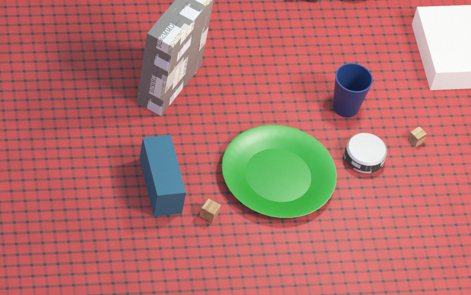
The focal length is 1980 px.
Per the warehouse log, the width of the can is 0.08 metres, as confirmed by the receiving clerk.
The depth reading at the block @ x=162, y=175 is 3.75 metres.
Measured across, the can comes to 0.08 metres.
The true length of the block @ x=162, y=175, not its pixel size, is 0.15 metres.
